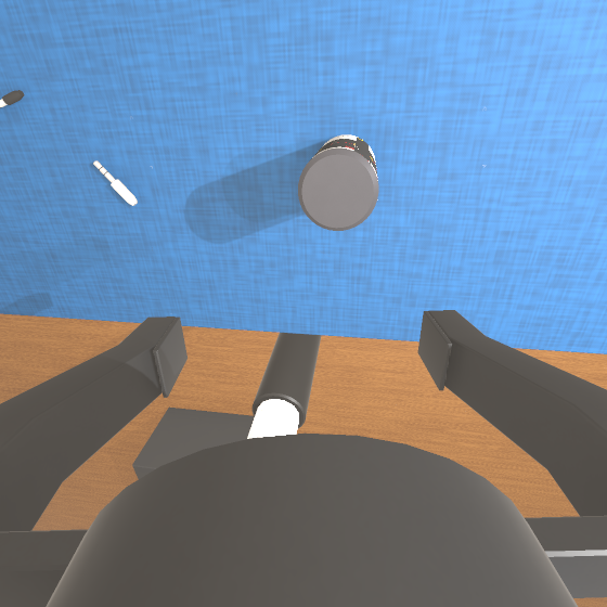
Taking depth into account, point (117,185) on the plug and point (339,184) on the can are 11.8 in apart.
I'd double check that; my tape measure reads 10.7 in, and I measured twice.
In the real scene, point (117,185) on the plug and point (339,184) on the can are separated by 10.7 in, point to point.
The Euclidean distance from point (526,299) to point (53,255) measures 23 in.
